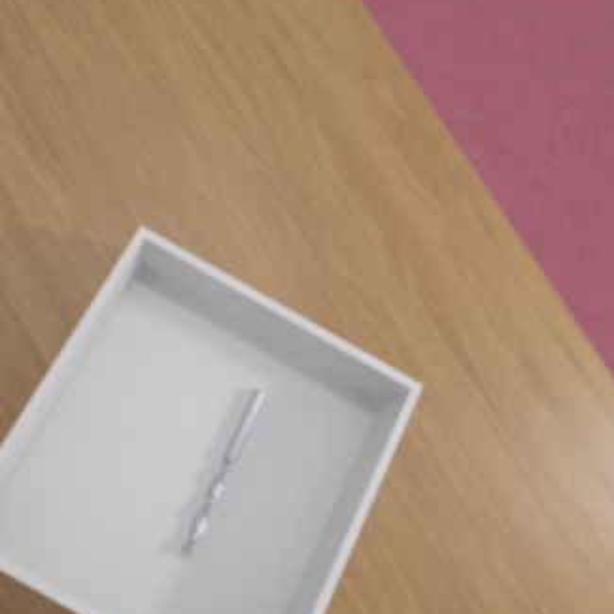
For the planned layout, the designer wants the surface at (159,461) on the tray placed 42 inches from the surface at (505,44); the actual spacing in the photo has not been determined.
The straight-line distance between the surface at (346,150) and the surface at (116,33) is 6.9 inches.
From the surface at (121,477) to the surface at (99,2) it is 12.4 inches.
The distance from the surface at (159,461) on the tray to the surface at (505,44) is 65 inches.
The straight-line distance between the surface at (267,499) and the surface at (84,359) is 5.2 inches.
